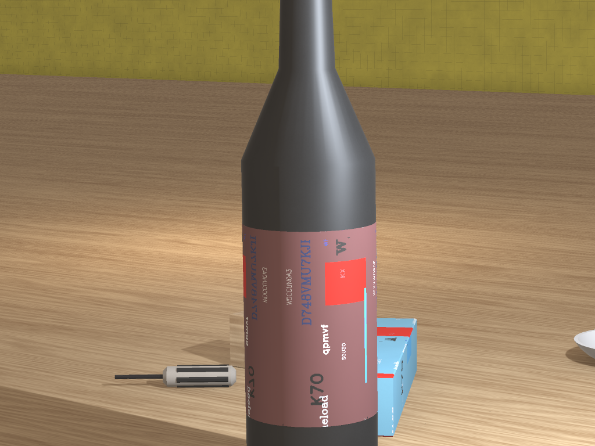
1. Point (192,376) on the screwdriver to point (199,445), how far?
15 centimetres
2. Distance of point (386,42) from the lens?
412 centimetres
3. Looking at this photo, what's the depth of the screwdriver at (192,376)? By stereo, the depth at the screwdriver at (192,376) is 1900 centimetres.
It looks closer to 126 centimetres, so I'd double-check that 1900 centimetres.
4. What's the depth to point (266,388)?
101 centimetres
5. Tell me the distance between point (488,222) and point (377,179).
43 centimetres
